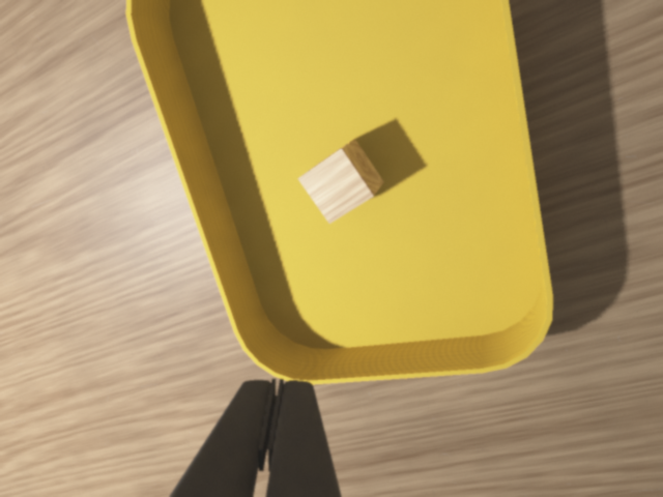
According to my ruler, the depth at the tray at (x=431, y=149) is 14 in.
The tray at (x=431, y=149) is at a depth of 14 in.
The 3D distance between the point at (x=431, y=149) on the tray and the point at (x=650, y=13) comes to 5.5 in.
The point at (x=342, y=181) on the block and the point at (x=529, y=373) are 7.9 in apart.
